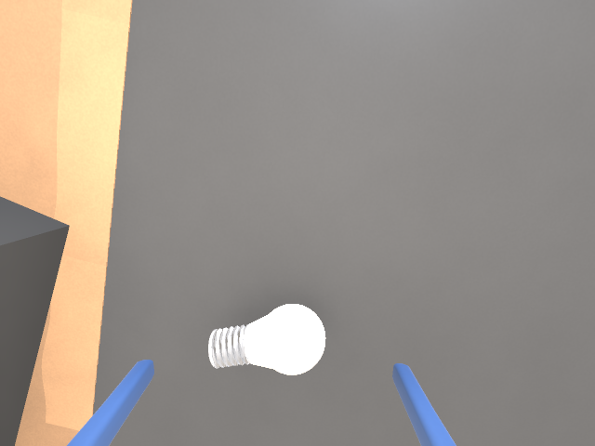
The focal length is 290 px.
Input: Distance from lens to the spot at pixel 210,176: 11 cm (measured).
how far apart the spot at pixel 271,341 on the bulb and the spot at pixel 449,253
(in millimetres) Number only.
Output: 73
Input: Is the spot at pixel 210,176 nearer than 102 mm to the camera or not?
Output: No
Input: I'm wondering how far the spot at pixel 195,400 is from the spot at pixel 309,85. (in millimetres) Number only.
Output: 141
